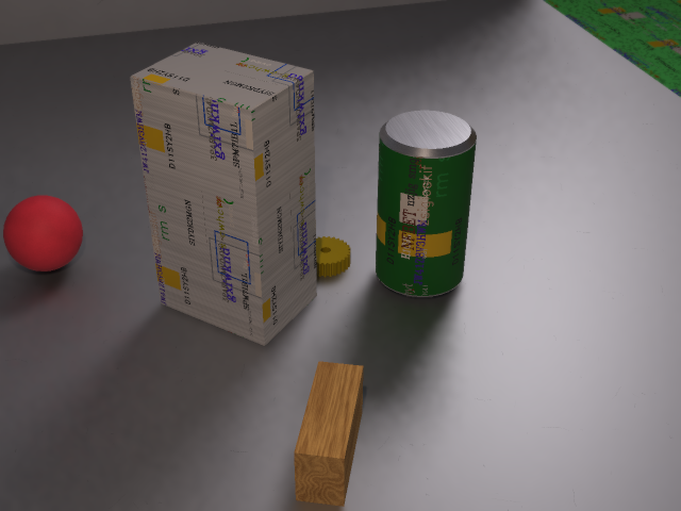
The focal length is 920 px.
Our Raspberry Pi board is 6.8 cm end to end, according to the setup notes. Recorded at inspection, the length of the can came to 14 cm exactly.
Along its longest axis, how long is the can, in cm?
14 cm.
